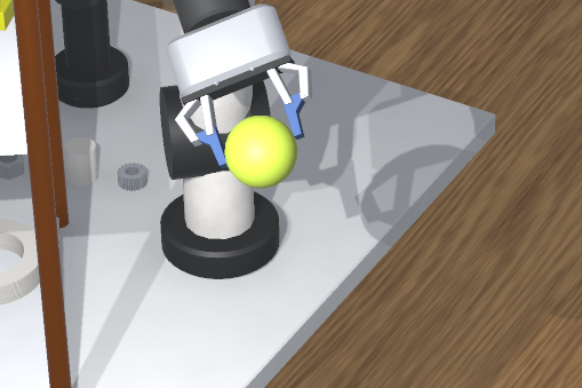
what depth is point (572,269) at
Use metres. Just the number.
3.52

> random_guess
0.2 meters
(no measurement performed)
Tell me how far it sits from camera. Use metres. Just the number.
3.52

